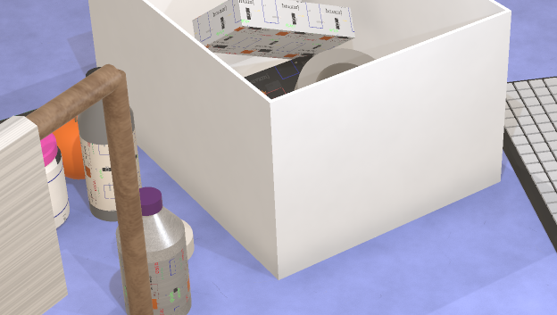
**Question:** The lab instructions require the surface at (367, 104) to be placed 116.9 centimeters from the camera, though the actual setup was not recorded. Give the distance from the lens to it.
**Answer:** Roughly 144.9 centimeters.

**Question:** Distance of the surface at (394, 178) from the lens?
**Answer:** Roughly 152.4 centimeters.

